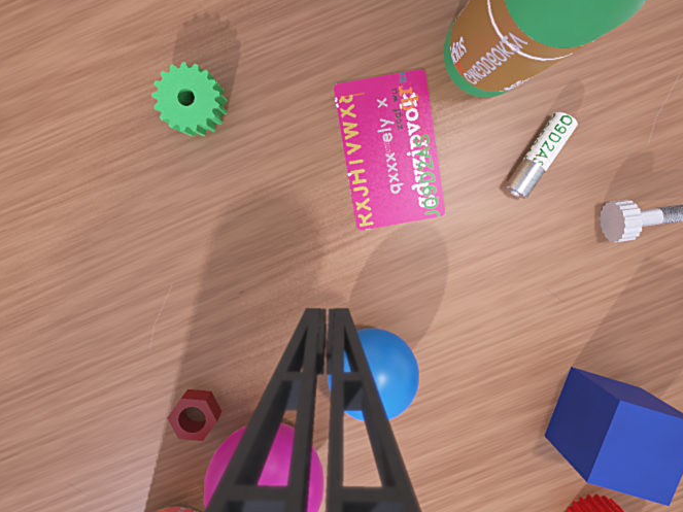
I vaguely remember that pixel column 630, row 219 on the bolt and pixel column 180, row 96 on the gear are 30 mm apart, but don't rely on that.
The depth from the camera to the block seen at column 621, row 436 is 243 mm.
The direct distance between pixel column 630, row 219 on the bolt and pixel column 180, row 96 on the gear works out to 258 mm.
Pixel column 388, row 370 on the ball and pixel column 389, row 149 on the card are 126 mm apart.
